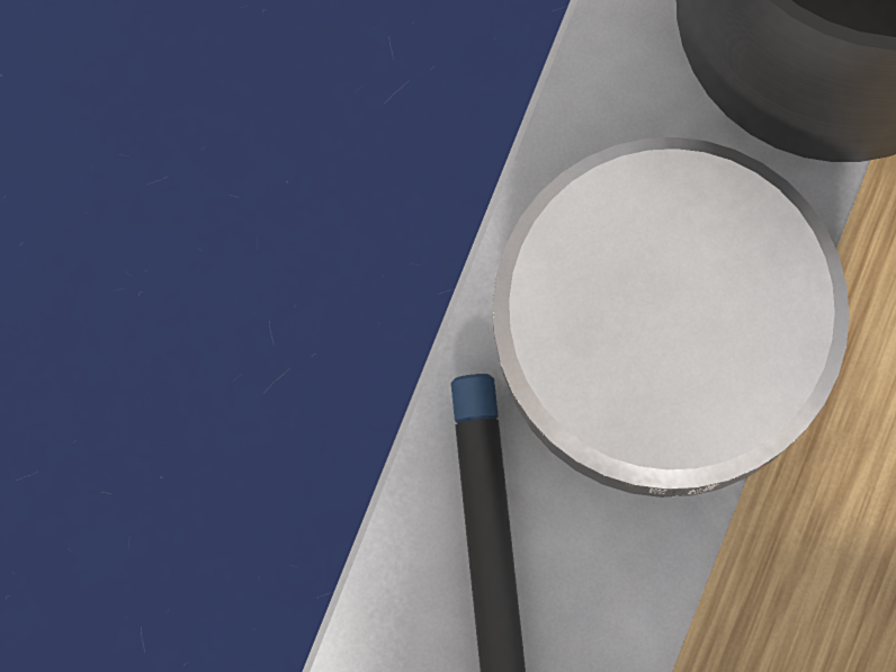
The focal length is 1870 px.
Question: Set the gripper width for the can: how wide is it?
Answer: 9 centimetres

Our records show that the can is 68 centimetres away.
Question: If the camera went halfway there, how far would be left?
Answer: 34 centimetres

